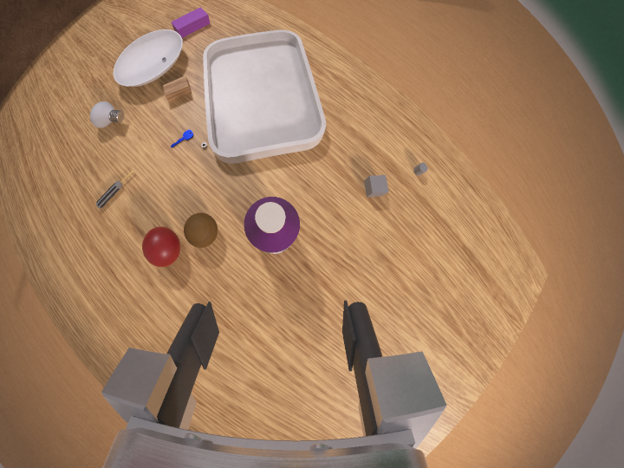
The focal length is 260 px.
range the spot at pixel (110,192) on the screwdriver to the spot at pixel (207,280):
26 centimetres
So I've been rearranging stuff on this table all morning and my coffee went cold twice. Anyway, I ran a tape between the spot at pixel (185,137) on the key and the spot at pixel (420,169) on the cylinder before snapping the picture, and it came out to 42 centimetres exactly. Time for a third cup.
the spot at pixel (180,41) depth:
38 centimetres
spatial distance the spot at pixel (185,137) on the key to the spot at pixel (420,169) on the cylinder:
42 centimetres
